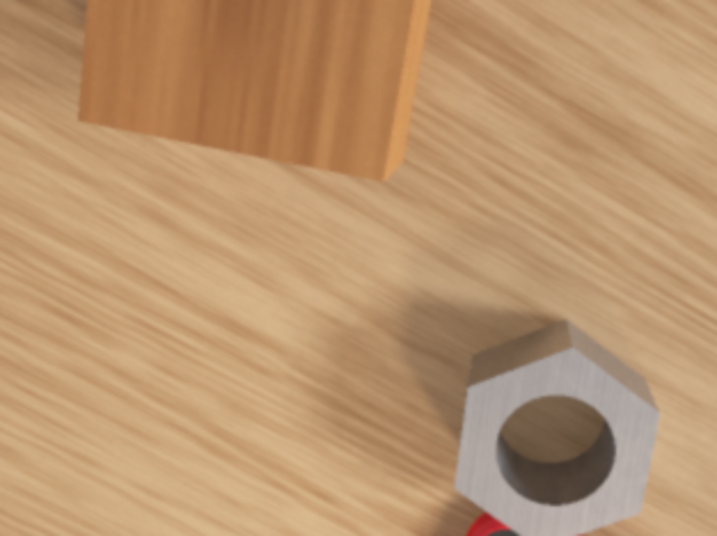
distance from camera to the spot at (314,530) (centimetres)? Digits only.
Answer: 21.2
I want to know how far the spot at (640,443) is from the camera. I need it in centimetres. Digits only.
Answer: 17.4
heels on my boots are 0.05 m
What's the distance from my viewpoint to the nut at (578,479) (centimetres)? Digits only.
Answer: 18.8
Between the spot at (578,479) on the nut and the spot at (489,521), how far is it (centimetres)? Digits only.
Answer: 2.3
